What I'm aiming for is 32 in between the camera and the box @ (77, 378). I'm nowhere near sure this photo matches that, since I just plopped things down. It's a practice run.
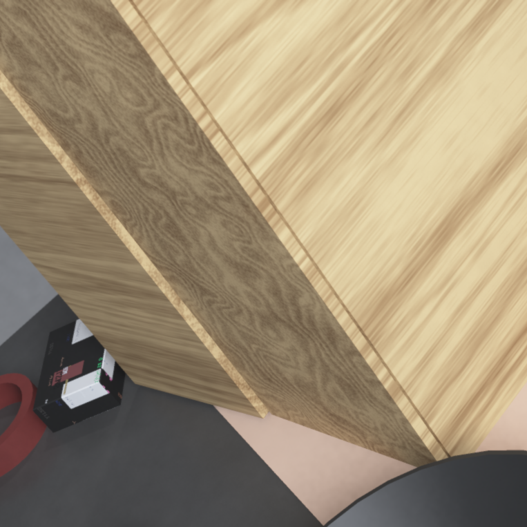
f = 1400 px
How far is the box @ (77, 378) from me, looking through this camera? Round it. 43 in
